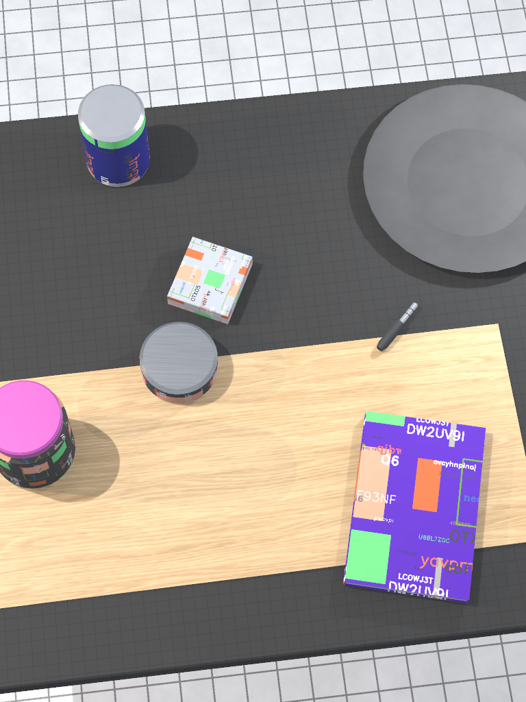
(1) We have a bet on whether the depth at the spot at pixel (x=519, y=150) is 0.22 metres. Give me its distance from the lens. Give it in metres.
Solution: Approx. 1.81 metres.
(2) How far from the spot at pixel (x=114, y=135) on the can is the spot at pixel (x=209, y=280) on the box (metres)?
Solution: Approx. 0.19 metres.
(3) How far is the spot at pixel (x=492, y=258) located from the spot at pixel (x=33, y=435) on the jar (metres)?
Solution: Approx. 0.56 metres.
